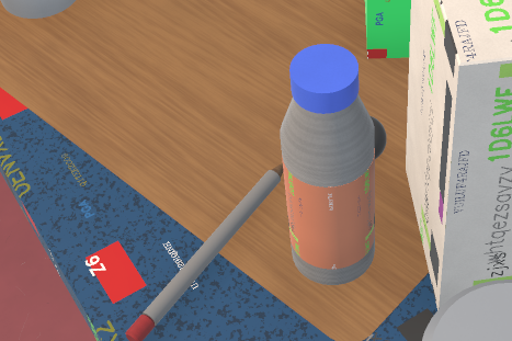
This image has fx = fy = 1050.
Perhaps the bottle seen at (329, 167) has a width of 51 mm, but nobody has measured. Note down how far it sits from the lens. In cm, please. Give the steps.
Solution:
True span ≈ 4.2 cm
Opposite edges: (283, 164), (374, 164)
Apparent span = 374 - 283 = 91 px
Distance from the camera = focal length × true span / apparent span = 1050 × 4.2 / 91 = 48.5 cm
